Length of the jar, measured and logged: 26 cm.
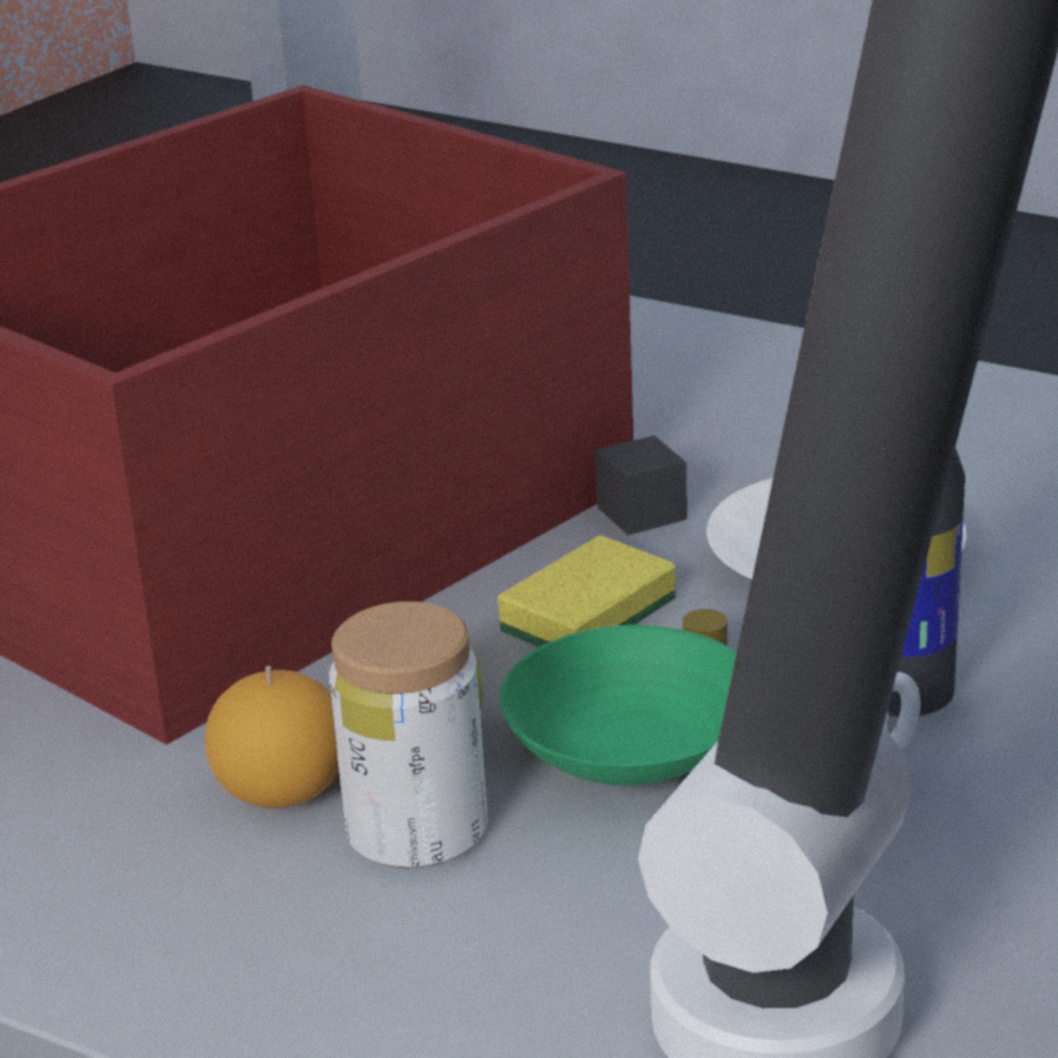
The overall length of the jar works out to 26 cm.
